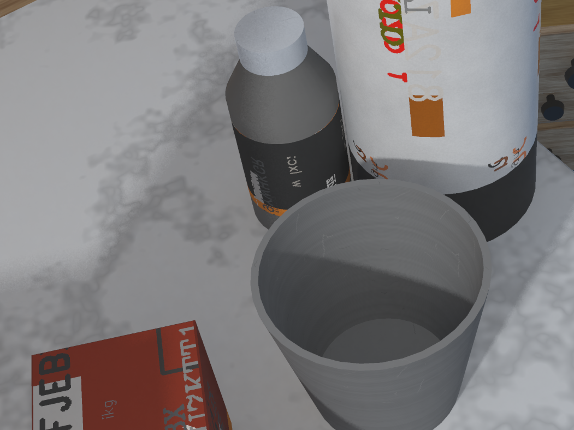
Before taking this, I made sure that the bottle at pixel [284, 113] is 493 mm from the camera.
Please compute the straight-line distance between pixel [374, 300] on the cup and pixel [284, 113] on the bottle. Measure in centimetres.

9.1

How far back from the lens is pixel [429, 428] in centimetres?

47

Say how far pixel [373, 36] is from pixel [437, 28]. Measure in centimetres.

2.7

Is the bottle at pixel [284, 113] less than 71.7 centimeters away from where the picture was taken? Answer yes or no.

yes

